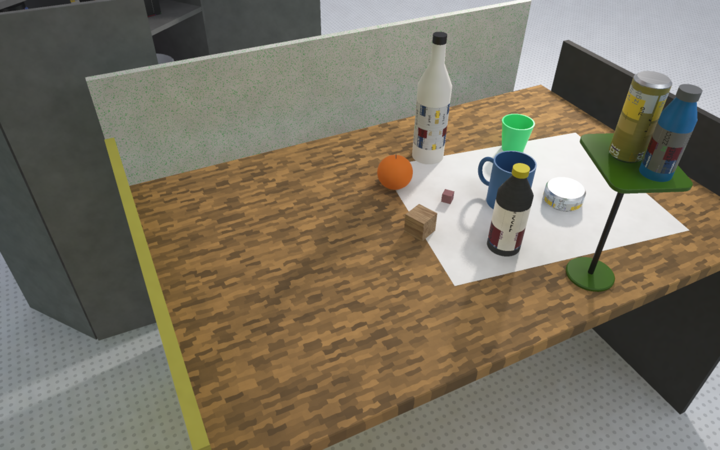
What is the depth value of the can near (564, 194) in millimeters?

1215 millimetres

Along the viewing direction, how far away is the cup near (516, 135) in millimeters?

1351 millimetres

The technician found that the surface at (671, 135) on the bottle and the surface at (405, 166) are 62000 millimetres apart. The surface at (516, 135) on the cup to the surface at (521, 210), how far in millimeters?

367 millimetres

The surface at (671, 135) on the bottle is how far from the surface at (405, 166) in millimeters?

Roughly 547 millimetres. The 62000 millimetres figure must have the wrong number or unit.

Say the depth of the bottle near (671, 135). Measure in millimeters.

814 millimetres

